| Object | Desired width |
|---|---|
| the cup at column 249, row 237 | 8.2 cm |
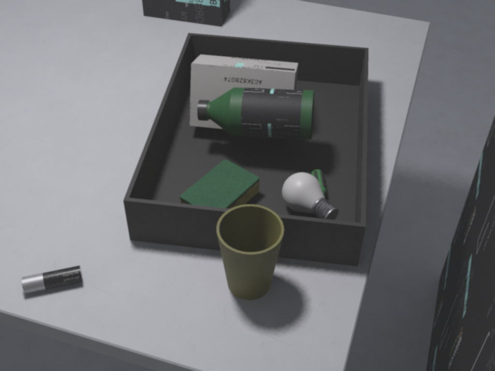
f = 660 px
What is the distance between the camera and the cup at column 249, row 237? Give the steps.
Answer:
Physical size ≈ 7.0 cm
Edges: (219, 244), (277, 258)
Size in pixels = √((277 − 219)² + (258 − 244)²) = 60 px
Distance = focal length × physical size ÷ size in pixels = 660 × 7.0 ÷ 60 = 77.0 cm
